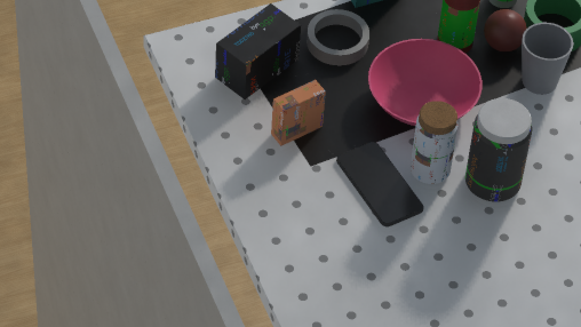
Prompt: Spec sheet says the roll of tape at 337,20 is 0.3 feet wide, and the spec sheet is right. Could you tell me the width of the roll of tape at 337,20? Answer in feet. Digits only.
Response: 0.3

